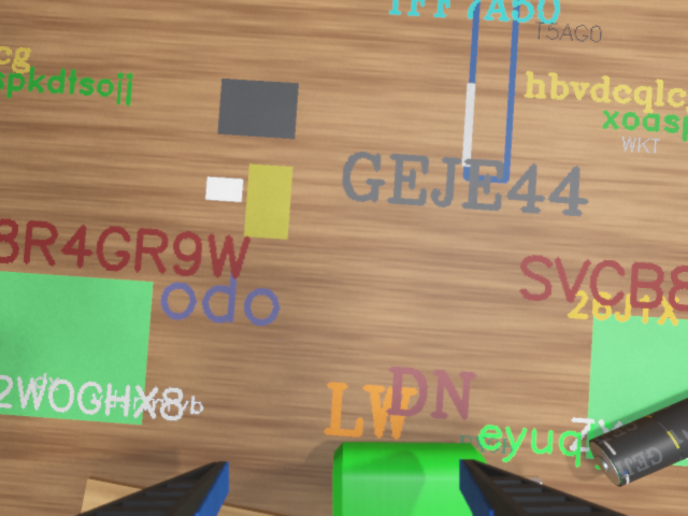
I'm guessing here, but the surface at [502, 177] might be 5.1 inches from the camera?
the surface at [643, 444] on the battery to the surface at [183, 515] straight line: 5.1 inches.
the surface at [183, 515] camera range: 3.1 inches.
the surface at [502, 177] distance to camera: 5.6 inches.
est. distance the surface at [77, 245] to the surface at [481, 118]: 5.6 inches.
